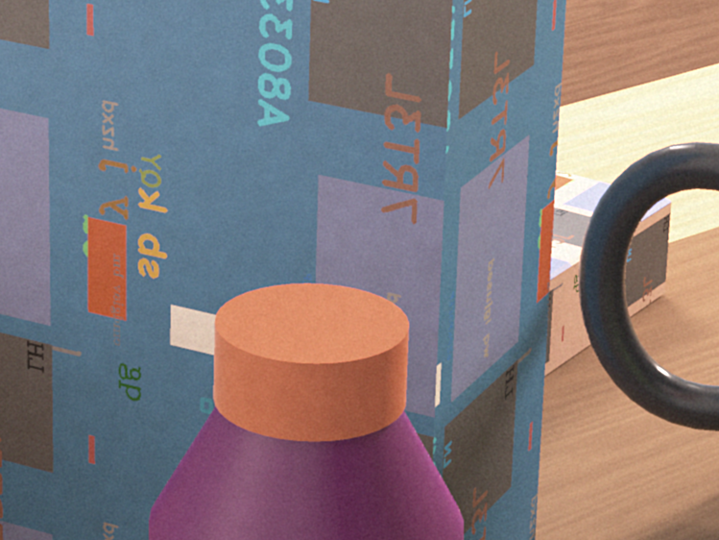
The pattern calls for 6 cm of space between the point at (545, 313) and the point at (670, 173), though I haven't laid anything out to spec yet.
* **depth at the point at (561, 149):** 87 cm
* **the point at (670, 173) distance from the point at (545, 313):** 4 cm
